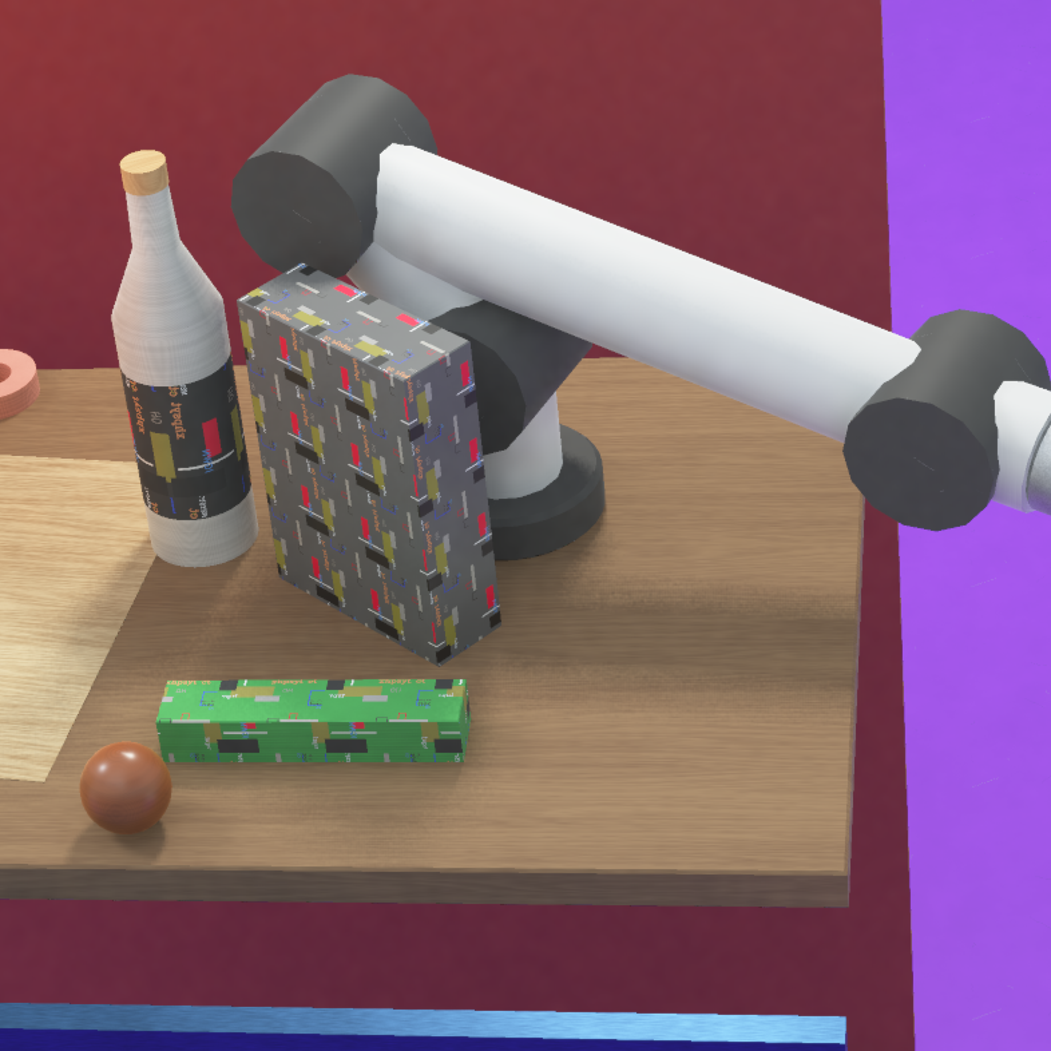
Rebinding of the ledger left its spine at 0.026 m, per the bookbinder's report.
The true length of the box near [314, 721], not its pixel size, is 0.2 m.
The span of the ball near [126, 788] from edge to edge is 0.06 m.
